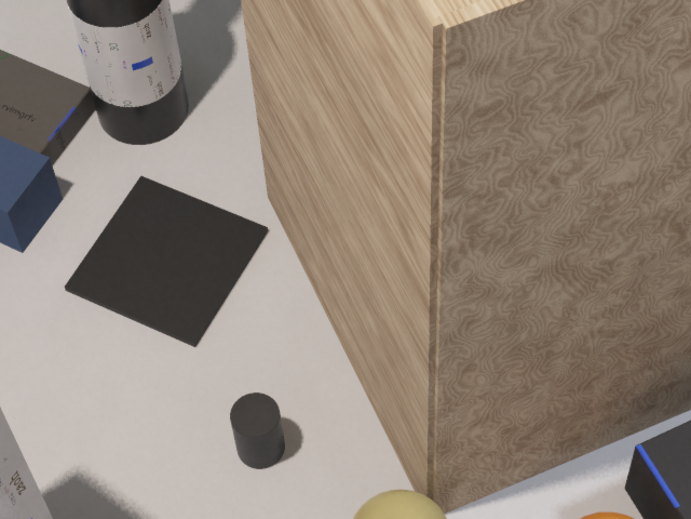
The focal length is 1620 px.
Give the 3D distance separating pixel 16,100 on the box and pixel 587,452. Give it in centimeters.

42.6 centimetres

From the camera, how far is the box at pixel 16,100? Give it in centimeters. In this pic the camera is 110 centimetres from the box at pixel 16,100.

110 centimetres

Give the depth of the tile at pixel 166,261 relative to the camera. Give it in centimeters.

104.8 centimetres

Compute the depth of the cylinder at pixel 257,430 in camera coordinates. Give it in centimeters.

93.7 centimetres

